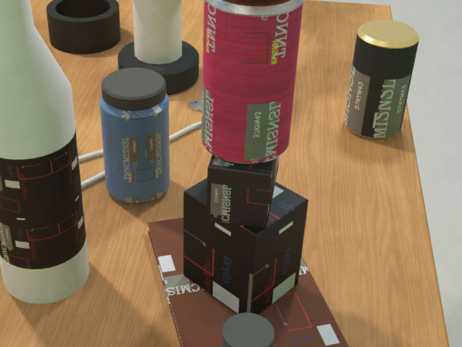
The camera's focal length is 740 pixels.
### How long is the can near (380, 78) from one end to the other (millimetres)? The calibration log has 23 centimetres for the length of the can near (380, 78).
230

